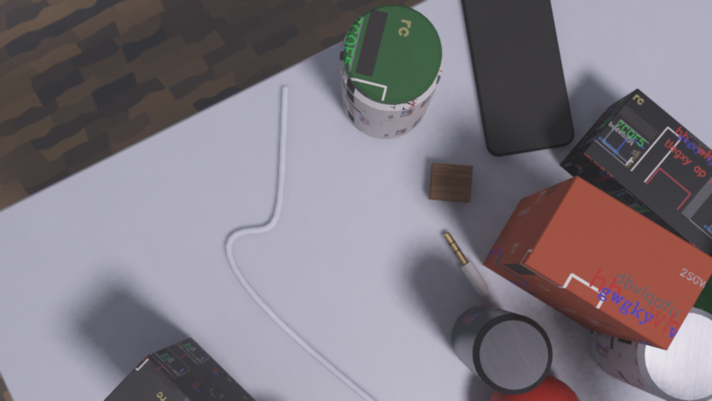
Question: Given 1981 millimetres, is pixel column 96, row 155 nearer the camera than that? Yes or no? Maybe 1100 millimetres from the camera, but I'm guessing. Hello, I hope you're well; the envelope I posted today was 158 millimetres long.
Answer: yes

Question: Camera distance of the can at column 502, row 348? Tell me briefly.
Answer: 544 millimetres from the camera.

